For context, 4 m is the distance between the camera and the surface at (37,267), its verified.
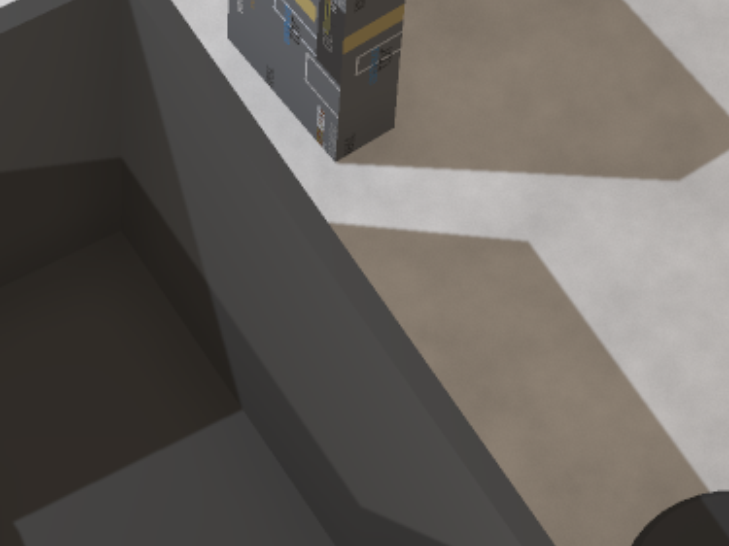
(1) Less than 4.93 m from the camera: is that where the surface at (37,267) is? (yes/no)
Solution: yes
